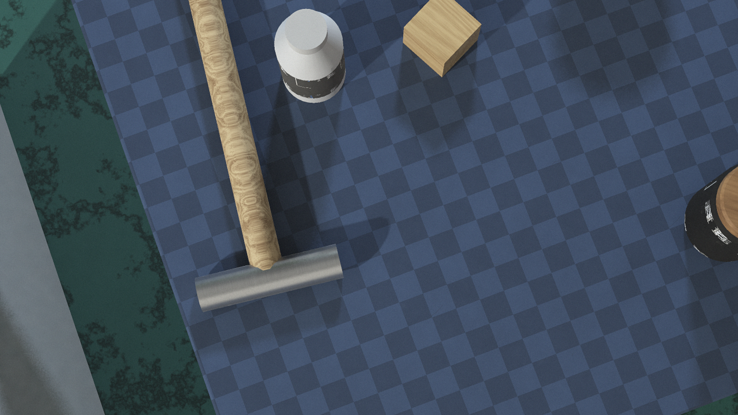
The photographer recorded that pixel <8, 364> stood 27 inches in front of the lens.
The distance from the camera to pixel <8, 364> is 27 inches.
